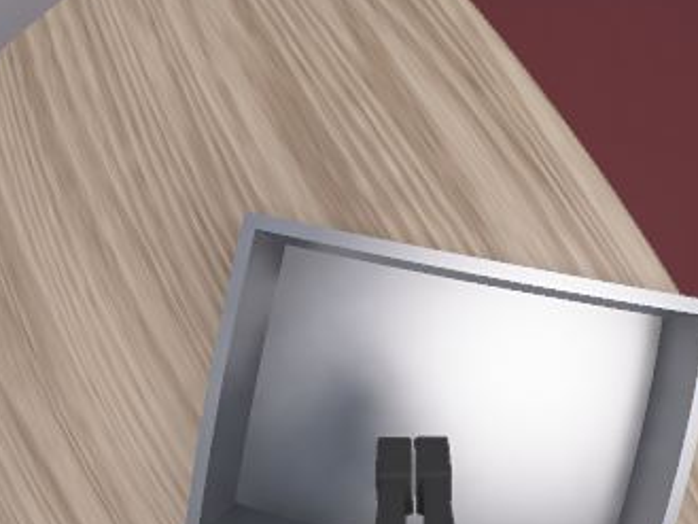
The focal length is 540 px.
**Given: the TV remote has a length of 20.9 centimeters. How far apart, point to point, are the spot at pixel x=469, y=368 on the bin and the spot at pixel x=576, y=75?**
roughly 95.8 centimeters

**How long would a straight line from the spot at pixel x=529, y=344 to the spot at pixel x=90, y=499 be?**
roughly 30.5 centimeters

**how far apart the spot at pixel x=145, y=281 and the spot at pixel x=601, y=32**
roughly 110.4 centimeters

